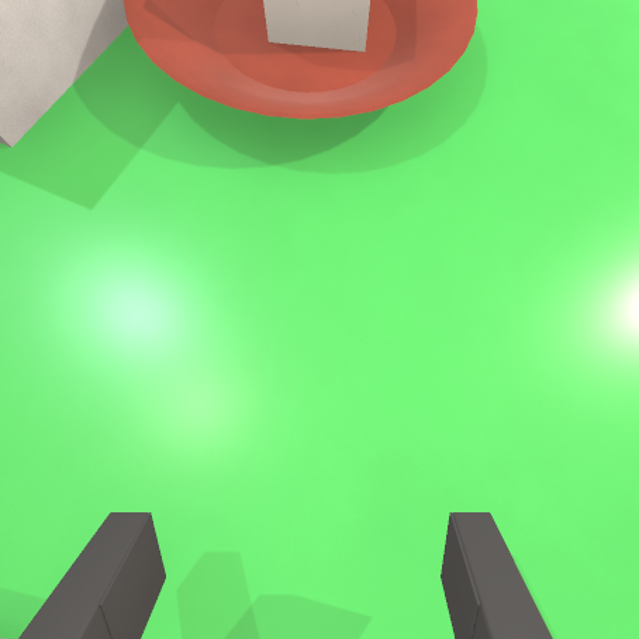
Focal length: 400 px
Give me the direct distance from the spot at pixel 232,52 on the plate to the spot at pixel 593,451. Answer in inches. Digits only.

9.3

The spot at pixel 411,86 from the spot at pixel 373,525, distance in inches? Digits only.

6.9

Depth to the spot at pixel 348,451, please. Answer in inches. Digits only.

5.5

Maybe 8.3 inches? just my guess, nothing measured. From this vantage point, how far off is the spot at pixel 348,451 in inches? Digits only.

5.5

